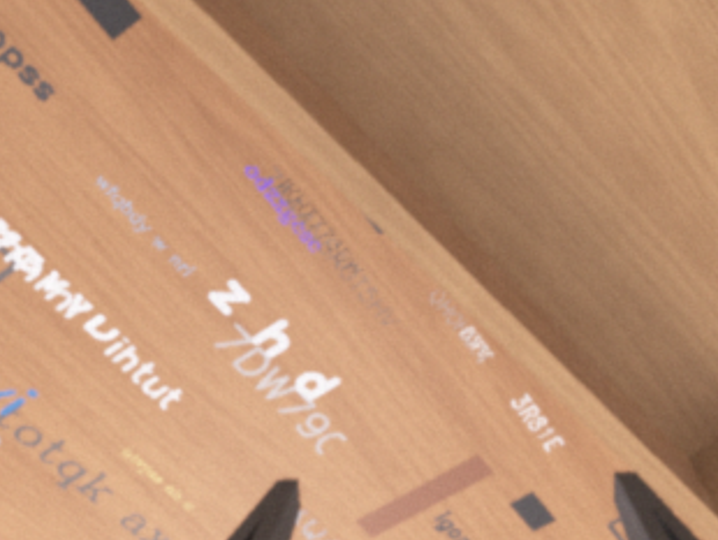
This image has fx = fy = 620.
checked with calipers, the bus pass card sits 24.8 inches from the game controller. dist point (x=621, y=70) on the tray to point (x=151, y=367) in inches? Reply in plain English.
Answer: Somewhere around 6.3 inches.
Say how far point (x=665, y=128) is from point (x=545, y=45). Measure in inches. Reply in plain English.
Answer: 1.5 inches
